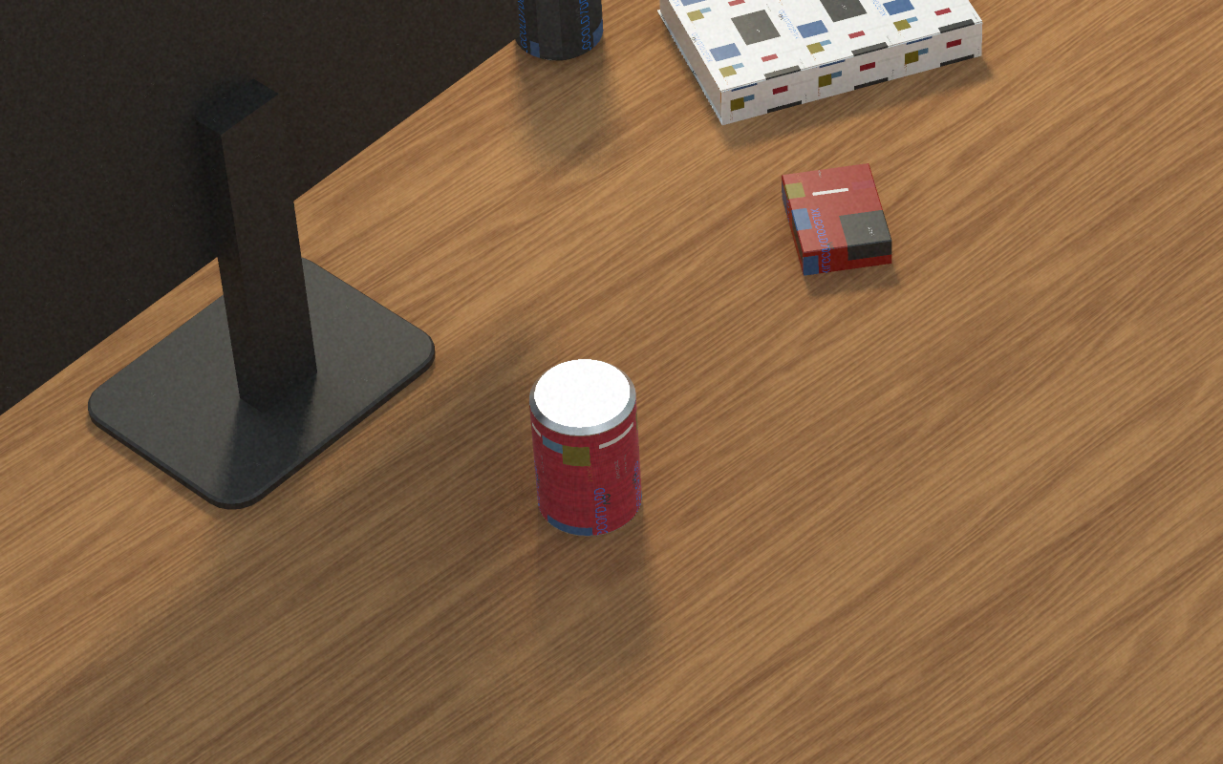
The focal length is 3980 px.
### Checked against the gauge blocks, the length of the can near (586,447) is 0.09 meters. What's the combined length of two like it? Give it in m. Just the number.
0.18

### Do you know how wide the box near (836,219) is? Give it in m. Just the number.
0.05

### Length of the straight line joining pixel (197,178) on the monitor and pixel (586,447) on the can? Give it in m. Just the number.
0.23

